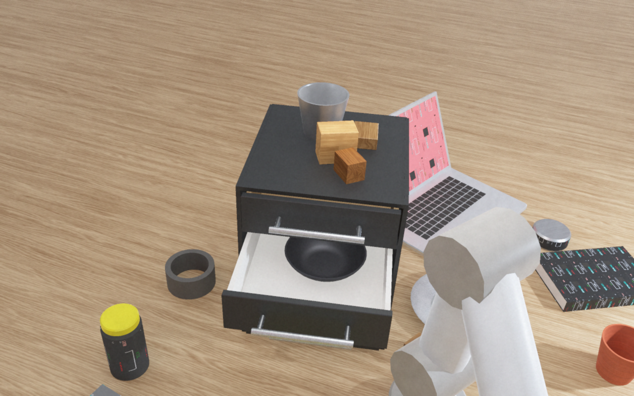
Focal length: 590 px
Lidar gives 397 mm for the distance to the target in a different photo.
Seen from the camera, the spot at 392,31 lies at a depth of 2460 mm.
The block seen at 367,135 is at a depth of 1032 mm.
